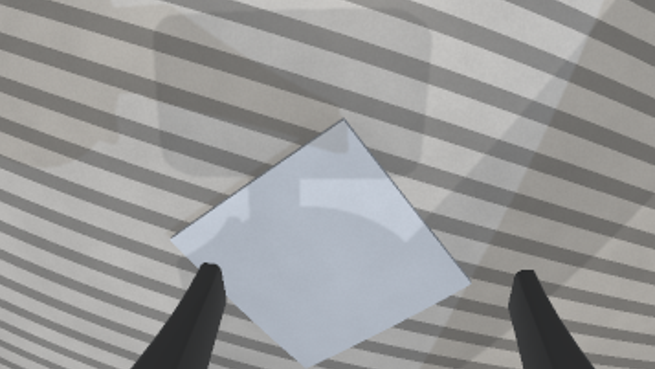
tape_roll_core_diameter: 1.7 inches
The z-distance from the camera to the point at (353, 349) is 7.3 inches.
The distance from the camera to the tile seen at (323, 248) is 6.4 inches.
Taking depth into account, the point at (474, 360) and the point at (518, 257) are 1.9 inches apart.
